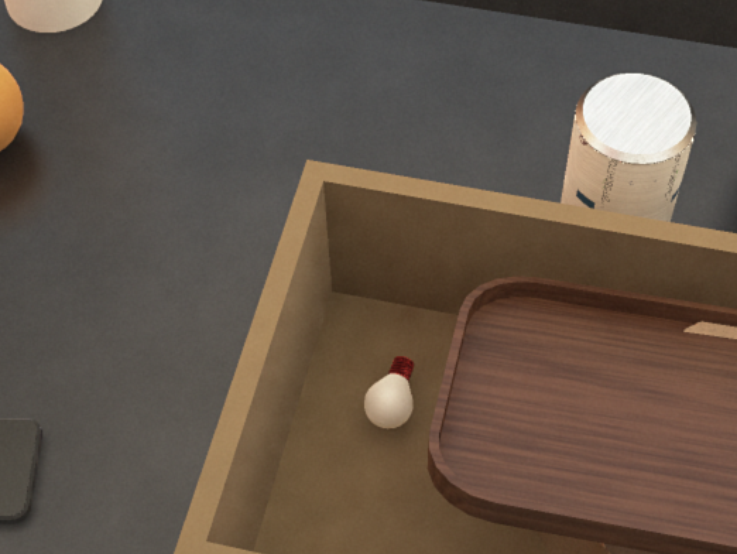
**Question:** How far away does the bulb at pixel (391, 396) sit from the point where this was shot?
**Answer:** Close to 79.7 centimeters.

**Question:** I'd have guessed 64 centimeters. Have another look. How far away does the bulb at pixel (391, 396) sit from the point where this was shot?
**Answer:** 79.7 centimeters.

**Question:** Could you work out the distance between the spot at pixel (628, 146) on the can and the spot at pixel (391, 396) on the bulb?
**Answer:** Just about 20.9 centimeters.

